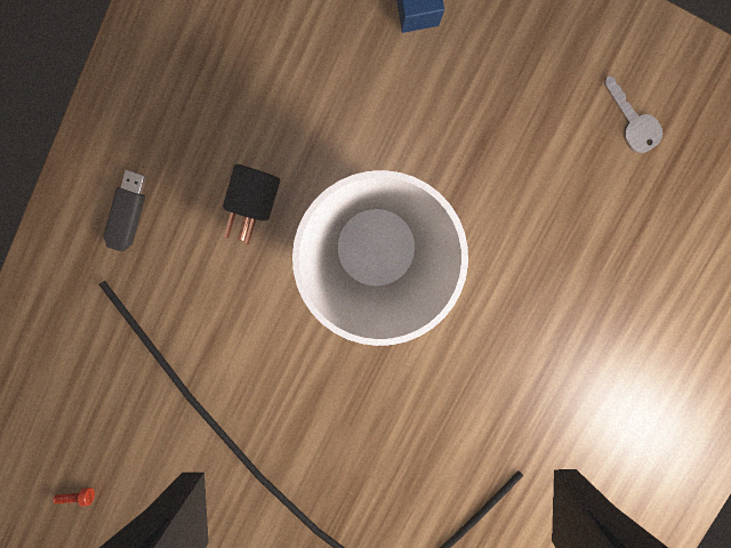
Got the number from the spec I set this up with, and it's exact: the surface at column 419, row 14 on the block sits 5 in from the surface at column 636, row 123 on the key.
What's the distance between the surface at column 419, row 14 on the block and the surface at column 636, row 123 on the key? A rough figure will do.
5 in

